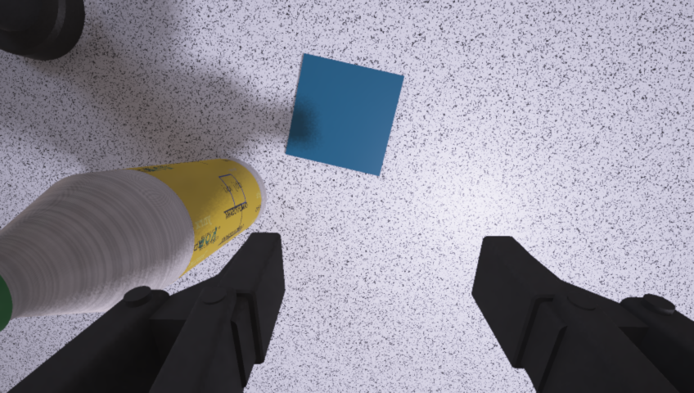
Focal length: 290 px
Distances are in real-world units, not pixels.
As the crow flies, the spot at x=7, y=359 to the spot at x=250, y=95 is 41 cm.
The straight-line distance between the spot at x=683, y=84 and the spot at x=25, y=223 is 43 cm.
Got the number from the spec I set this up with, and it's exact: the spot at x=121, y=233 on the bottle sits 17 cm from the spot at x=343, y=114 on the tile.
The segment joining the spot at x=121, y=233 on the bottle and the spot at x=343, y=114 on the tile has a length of 17 cm.
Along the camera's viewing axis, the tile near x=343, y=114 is 24 cm out.
